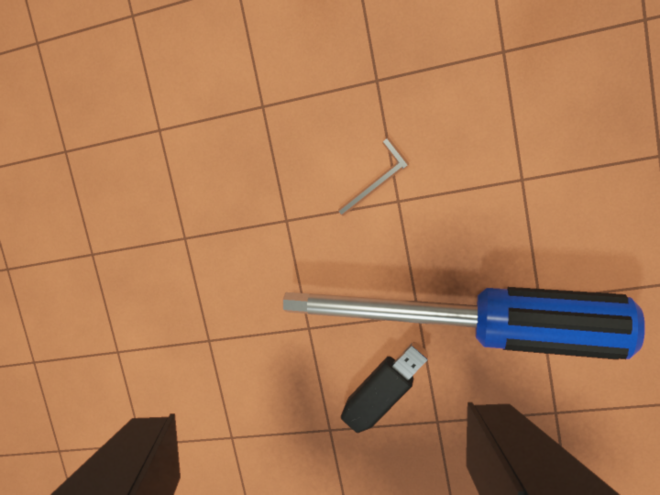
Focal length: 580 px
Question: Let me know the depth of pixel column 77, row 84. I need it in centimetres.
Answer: 24

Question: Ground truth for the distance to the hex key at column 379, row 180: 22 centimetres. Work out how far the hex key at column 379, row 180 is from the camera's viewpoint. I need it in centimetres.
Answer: 22

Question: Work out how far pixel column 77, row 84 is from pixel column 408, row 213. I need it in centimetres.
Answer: 14.8

